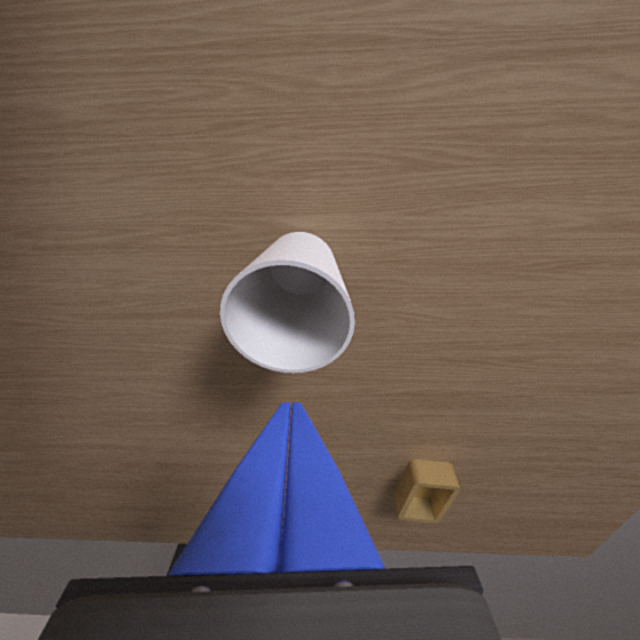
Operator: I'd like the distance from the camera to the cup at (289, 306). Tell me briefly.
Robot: The cup at (289, 306) is at a depth of 274 millimeters.
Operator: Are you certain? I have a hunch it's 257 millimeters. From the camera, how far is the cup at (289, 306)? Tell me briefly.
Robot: The z-distance from the camera to the cup at (289, 306) is 274 millimeters.
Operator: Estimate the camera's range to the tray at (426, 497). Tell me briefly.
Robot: The range from the camera to the tray at (426, 497) is 478 millimeters.
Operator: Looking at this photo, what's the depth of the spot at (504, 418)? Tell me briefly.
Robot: The depth of the spot at (504, 418) is 377 millimeters.
